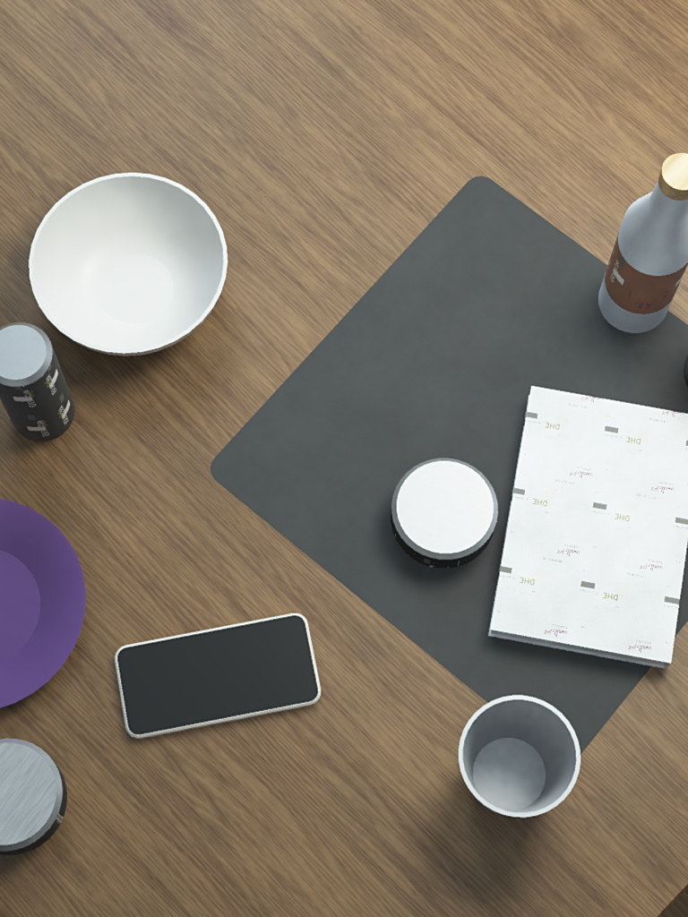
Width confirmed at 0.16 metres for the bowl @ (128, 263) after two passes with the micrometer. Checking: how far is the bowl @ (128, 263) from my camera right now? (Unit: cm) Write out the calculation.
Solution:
True size ≈ 16.0 cm, as given
Opposite edges: (30, 264), (227, 264)
Size in pixels = 227 - 30 = 197 px
Focal length ≈ 1820 px
Distance = focal length * true size / size in pixels = 1820 * 16.0 / 197 = 147.8 cm
